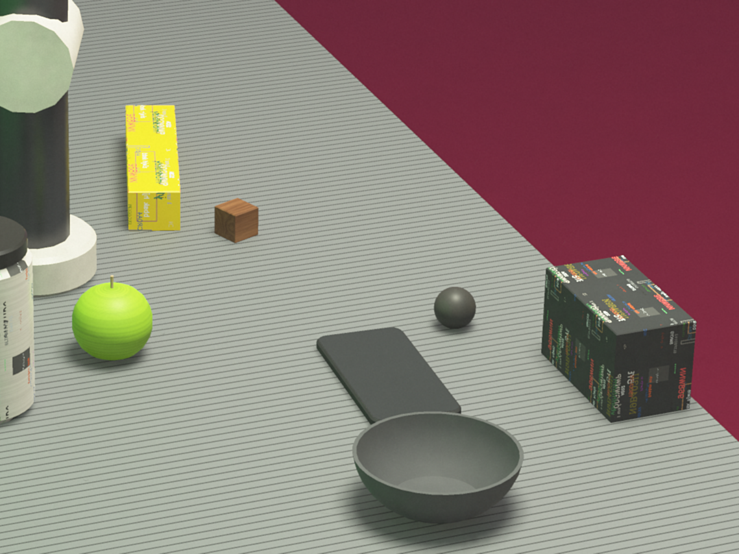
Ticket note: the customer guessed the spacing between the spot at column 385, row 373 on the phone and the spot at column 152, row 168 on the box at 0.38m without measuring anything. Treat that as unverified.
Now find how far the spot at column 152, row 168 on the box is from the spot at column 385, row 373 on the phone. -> 0.37m
